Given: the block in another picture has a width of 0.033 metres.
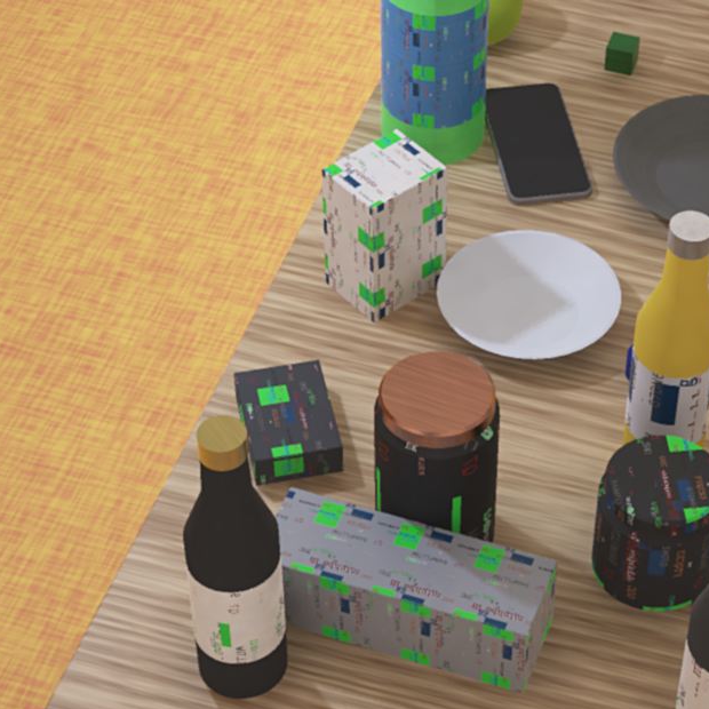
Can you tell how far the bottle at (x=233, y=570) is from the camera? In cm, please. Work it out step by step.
Physical span ~ 5.8 cm
Edges: (186, 560), (279, 552)
Span in the image = sqrt((279 - 186)**2 + (560 - 552)**2) = 93 px
Focal length ~ 2130 px
Distance from the camera = focal length * physical span / span in the image = 2130 * 5.8 / 93 = 132.8 cm
